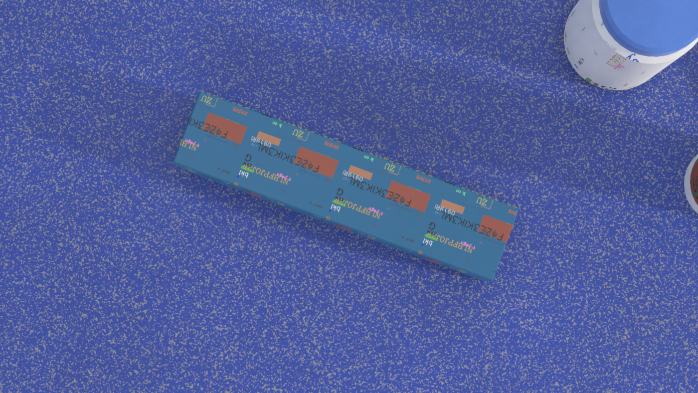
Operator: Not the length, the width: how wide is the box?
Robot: Roughly 46 millimetres
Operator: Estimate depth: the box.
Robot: Roughly 809 millimetres
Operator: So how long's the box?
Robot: Roughly 193 millimetres
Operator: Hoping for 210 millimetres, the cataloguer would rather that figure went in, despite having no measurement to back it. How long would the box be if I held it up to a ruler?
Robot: Roughly 193 millimetres
